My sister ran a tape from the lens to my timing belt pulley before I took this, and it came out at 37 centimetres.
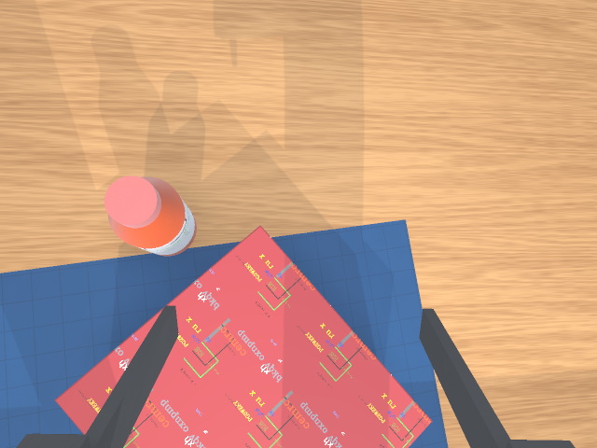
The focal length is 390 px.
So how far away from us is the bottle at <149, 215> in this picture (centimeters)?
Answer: 23.6 centimetres.
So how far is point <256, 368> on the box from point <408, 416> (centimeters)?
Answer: 10.5 centimetres.
